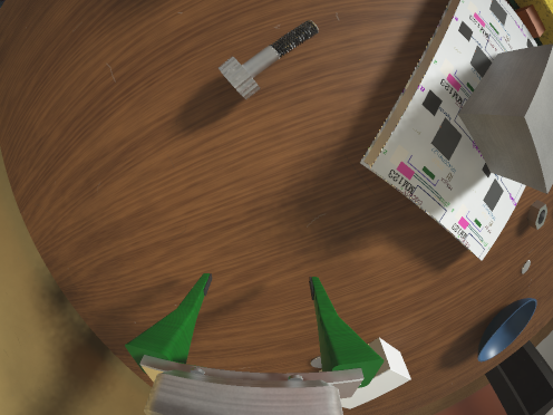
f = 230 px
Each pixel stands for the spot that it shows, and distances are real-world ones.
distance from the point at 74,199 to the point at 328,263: 22.1 cm
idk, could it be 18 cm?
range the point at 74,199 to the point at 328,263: 22.1 cm
